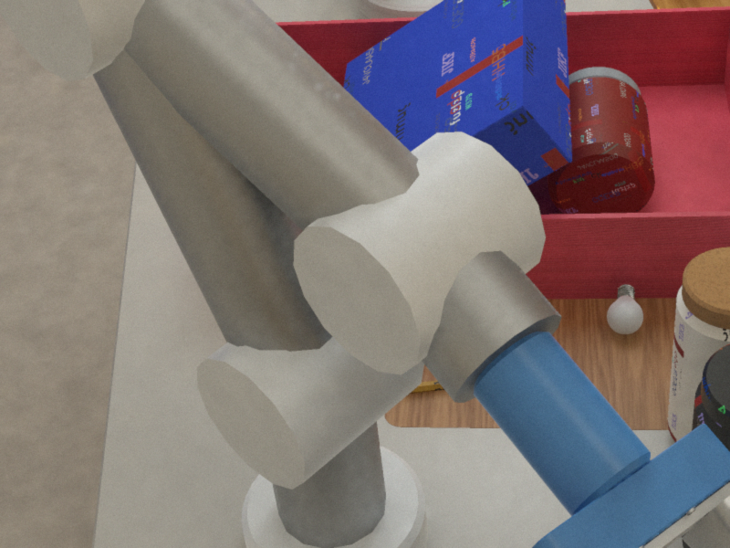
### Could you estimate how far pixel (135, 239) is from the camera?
~1106 mm.

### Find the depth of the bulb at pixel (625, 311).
~965 mm.

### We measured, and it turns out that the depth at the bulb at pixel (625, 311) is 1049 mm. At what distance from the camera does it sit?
1049 mm.

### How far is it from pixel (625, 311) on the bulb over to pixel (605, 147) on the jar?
~136 mm.

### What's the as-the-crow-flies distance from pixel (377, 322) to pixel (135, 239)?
~517 mm.

